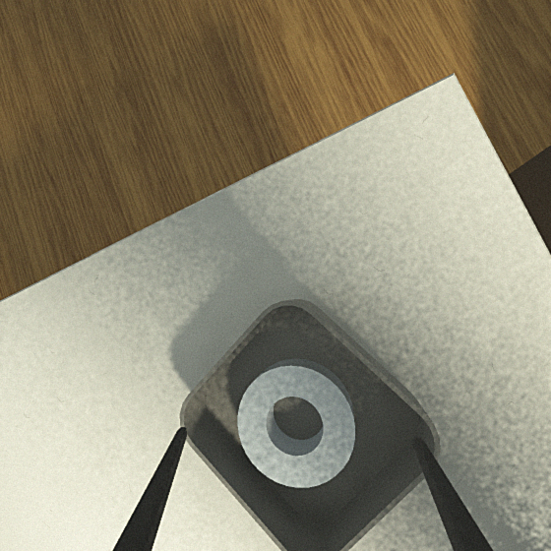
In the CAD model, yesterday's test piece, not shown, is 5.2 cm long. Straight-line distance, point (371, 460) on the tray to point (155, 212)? 102.8 cm
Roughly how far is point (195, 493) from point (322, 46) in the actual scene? 114.4 cm
